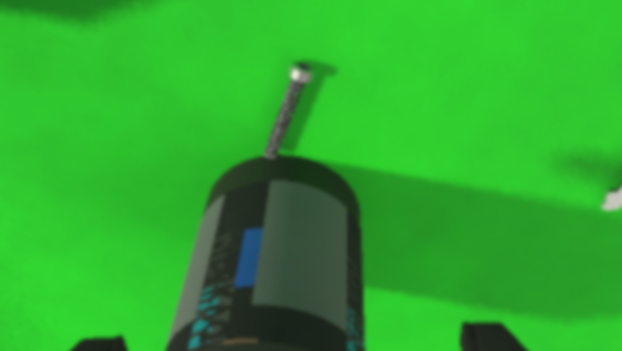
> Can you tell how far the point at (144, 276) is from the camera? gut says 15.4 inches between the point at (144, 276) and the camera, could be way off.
10.1 inches.
